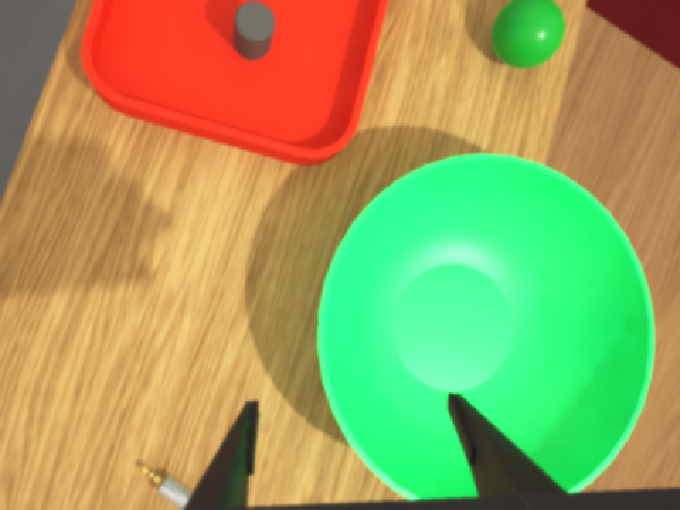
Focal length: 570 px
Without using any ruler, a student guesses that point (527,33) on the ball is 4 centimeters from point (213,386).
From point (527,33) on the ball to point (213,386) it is 27 centimeters.
